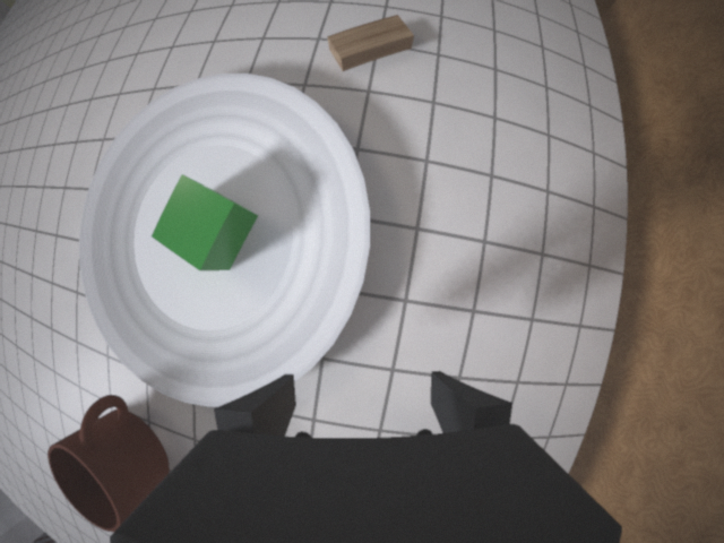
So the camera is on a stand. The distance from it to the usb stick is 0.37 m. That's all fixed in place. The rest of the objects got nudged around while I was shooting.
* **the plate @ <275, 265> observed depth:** 0.199 m
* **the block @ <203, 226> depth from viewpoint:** 0.158 m
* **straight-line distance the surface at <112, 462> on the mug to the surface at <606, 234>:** 0.414 m
